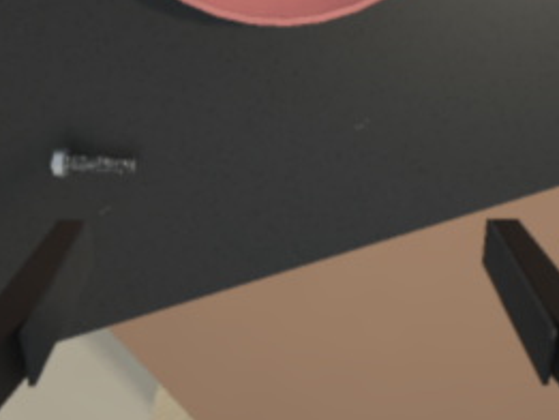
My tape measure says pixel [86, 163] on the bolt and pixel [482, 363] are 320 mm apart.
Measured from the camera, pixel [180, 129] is 462 mm away.
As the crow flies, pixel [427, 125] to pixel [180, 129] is 160 mm.
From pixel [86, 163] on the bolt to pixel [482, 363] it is 320 mm.
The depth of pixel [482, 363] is 542 mm.
